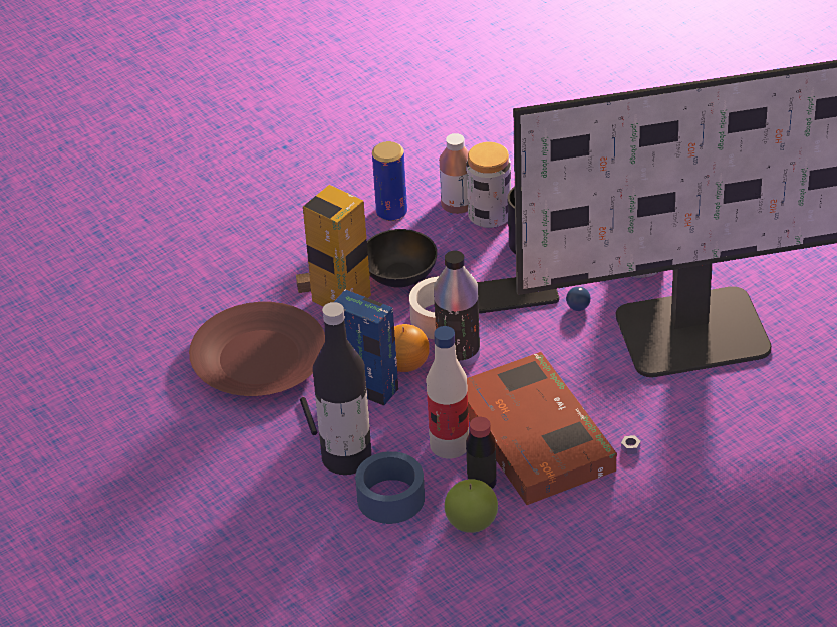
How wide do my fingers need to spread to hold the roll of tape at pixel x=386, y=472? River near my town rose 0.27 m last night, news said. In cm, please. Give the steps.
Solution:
Distance ≈ 333.0 cm
Edges: (356, 490), (424, 484)
Span in the image = √((424 − 356)² + (490 − 484)²) = 68 px
Focal length ≈ 2280 px
Physical span = distance × span in the image ÷ focal length = 333.0 × 68 ÷ 2280 = 9.9 cm
